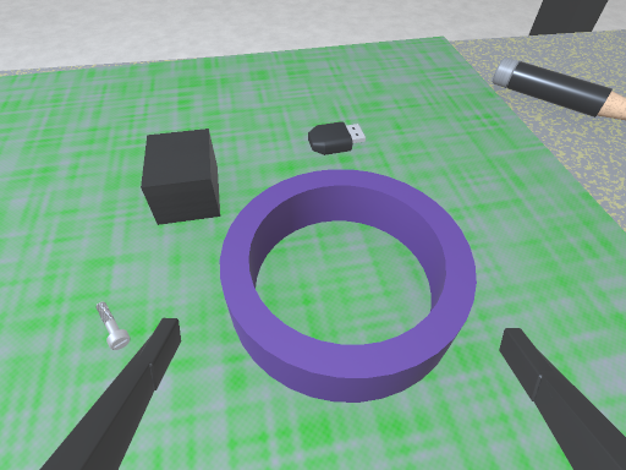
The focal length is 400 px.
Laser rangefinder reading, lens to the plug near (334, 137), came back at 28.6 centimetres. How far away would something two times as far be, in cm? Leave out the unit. 57.2
